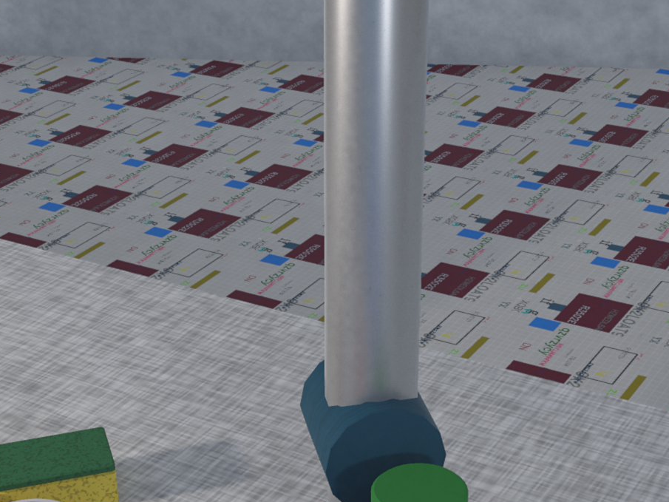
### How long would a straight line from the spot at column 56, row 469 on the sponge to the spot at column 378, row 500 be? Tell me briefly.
Just about 32.7 centimeters.

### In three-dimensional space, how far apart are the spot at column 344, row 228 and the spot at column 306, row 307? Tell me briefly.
I get 194.1 centimeters.

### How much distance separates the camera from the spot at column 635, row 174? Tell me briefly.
Roughly 343.4 centimeters.

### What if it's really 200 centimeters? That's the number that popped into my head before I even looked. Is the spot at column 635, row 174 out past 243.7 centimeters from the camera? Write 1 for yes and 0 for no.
1

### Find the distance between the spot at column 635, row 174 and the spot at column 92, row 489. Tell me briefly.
It's about 247.5 centimeters.

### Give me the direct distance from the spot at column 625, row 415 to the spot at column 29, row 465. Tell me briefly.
Straight line: 49.9 centimeters.

